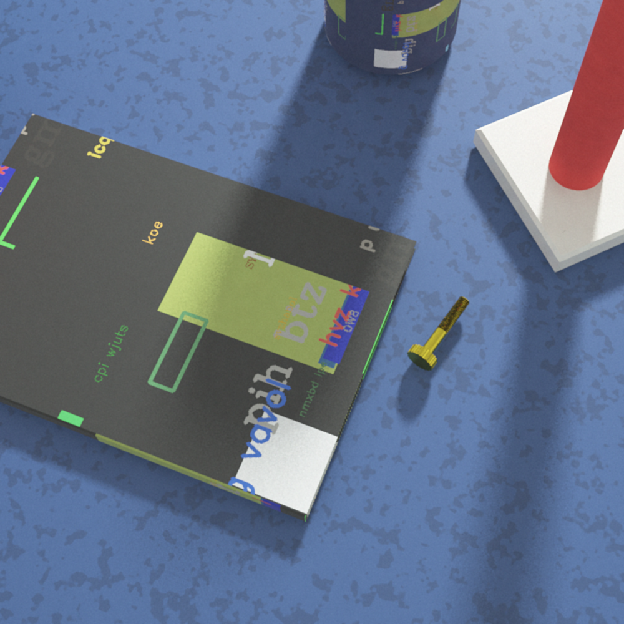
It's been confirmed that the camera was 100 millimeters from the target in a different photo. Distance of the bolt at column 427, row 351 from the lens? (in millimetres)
approximately 484 millimeters
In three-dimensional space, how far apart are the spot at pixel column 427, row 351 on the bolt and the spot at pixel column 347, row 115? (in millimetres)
approximately 150 millimeters
